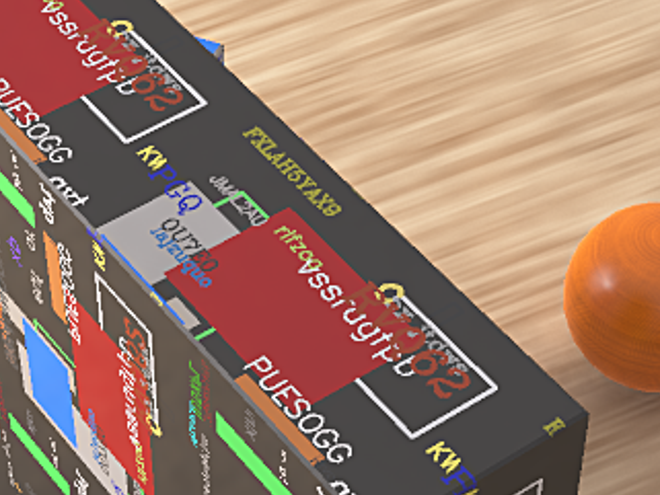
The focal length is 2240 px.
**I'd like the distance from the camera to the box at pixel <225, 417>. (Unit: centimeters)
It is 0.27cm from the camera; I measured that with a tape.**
Roughly 45.4cm. The 0.27cm figure must have the wrong number or unit.

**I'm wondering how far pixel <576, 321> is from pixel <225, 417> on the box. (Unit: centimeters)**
around 36.3cm

